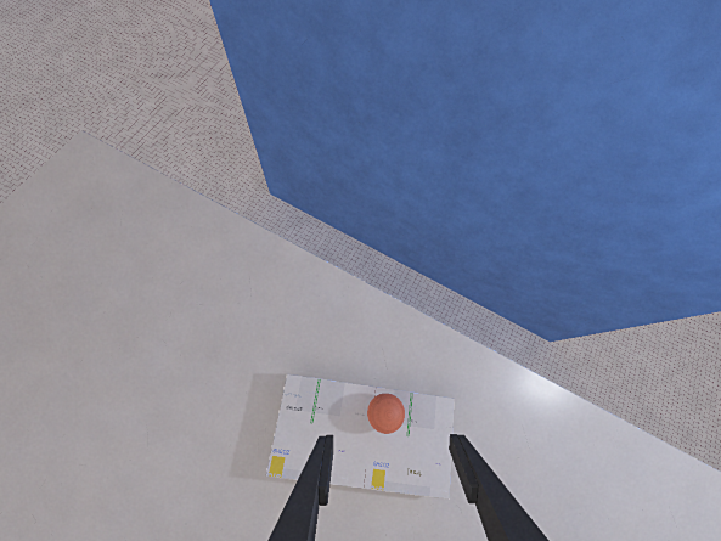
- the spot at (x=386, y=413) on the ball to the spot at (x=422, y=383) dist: 10.2 centimeters
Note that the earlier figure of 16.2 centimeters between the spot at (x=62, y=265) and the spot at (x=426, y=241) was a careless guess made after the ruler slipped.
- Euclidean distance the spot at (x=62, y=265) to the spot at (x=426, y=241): 79.1 centimeters
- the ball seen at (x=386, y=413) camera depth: 34.2 centimeters
